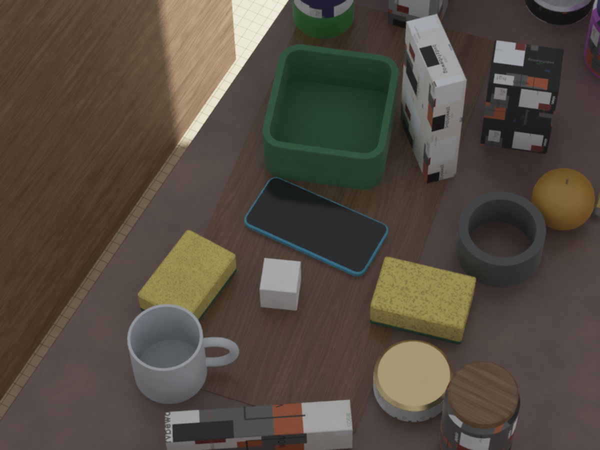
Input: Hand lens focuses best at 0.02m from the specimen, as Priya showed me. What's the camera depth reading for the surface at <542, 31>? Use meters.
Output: 2.11m
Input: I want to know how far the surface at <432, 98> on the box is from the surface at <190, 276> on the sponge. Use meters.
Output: 0.33m
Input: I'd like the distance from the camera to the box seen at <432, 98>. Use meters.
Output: 1.86m
